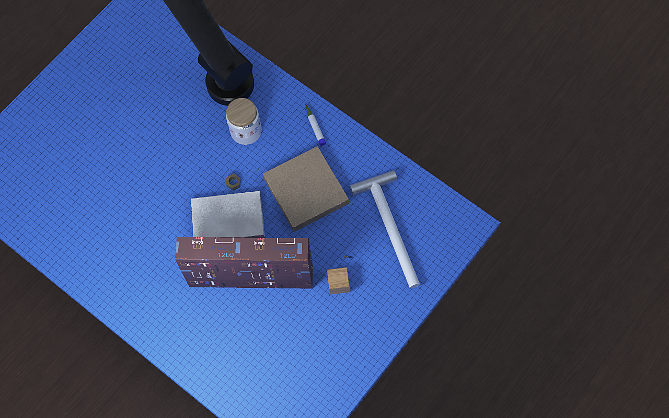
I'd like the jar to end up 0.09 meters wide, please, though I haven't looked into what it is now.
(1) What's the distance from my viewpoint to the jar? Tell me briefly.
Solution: 2.5 meters, roughly.
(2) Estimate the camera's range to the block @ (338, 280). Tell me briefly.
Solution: Roughly 2.42 meters from the viewpoint.
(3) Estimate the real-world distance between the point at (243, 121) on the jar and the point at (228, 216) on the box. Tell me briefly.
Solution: About 0.22 meters.
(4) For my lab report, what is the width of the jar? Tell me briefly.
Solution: 0.07 meters, roughly.
